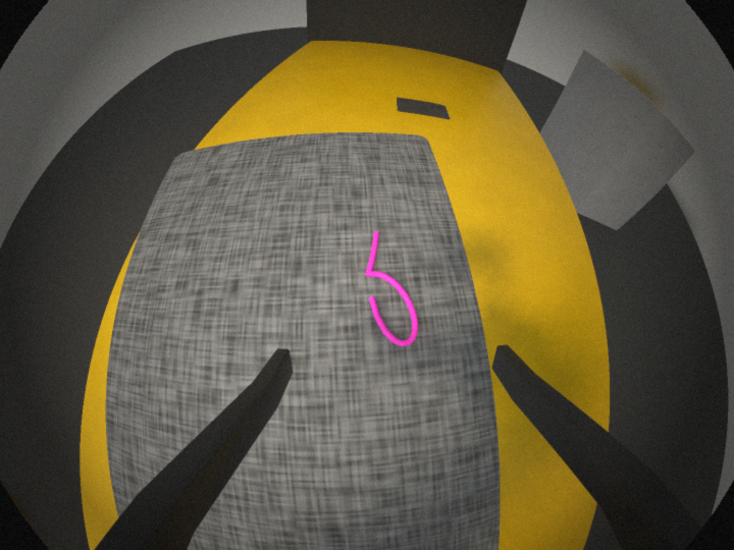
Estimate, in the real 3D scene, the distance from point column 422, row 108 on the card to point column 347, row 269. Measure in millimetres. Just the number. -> 316
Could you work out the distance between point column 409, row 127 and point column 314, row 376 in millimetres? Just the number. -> 334
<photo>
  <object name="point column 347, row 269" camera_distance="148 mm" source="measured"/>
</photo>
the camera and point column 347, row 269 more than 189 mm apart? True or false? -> False
